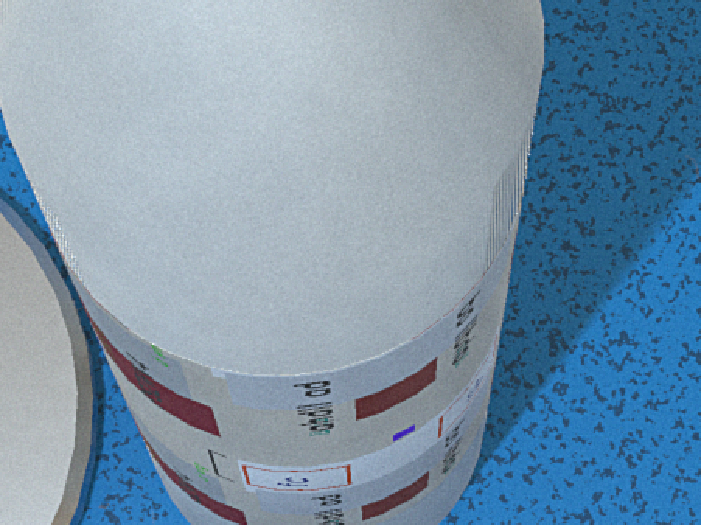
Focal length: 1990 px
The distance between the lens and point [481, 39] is 253 mm.
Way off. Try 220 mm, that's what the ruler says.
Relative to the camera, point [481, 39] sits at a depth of 220 mm.
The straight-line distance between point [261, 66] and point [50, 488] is 188 mm.
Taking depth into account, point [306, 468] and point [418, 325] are 54 mm apart.
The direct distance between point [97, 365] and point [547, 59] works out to 113 mm.
